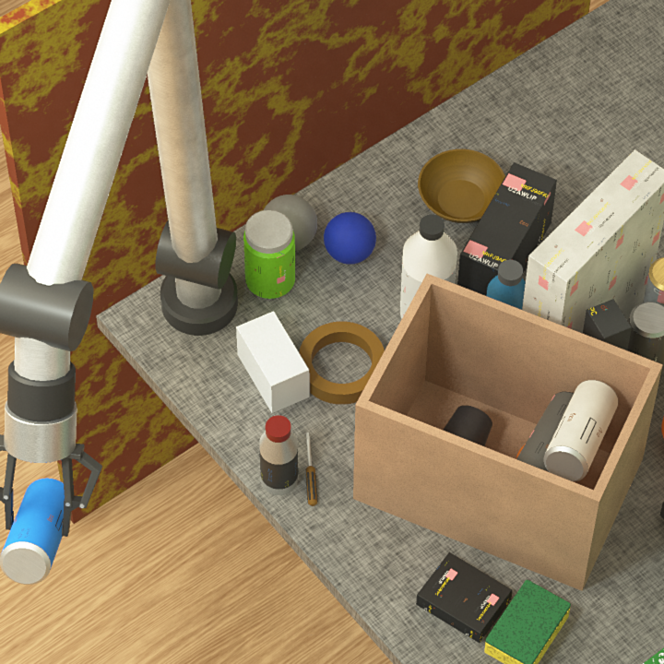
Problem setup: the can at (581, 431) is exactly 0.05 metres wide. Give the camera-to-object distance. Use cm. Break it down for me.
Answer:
True span ≈ 5.0 cm (given)
Endpoints: (561, 420), (601, 439)
Span in pixels = √((601 − 561)² + (439 − 420)²) = 44 px
Focal length ≈ 2580 px
Depth = focal length × true span / span in pixels = 2580 × 5.0 / 44 = 293.2 cm
